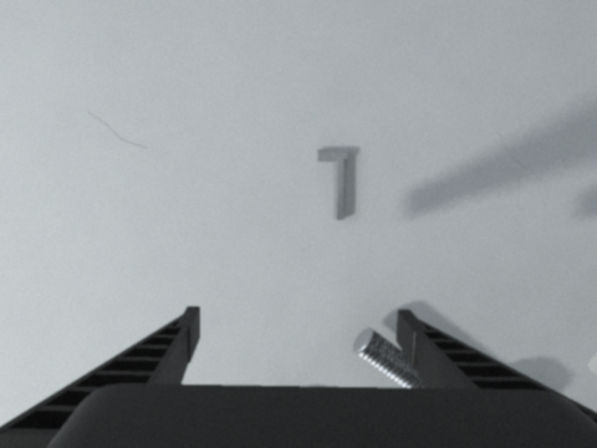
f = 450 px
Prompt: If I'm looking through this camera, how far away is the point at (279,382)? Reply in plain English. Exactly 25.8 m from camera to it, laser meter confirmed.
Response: Roughly 25.8 cm. The 25.8 m figure must have the wrong number or unit.

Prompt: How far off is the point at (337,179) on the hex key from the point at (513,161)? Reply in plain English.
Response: approx 9.5 cm

